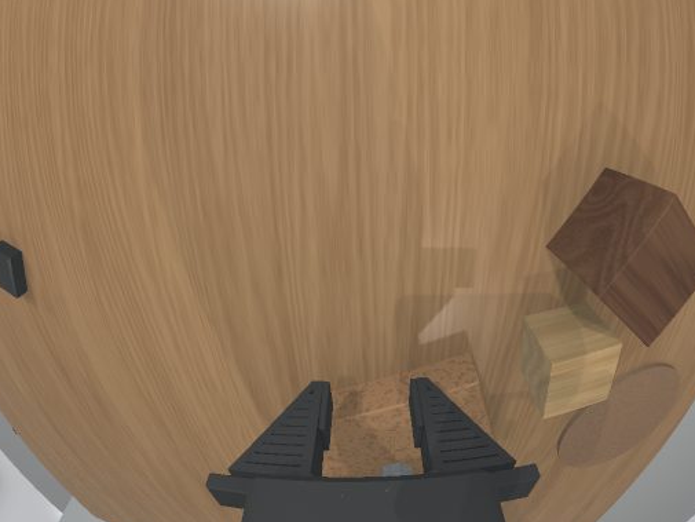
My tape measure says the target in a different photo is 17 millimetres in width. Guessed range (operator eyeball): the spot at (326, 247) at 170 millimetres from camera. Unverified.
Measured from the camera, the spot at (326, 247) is 133 millimetres away.
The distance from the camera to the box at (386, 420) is 141 millimetres.
